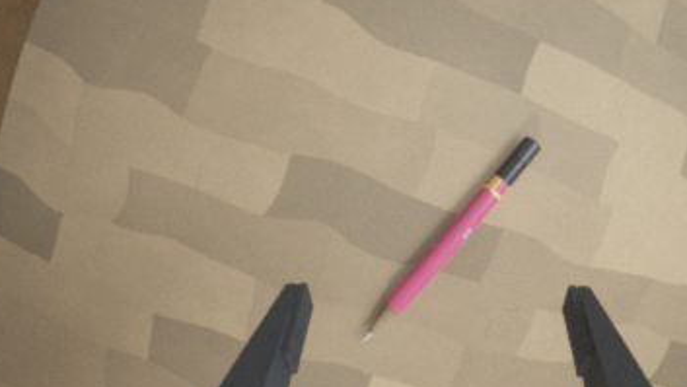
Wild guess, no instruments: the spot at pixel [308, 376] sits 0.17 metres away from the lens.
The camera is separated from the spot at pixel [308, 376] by 0.251 metres.
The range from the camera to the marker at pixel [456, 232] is 0.23 metres.
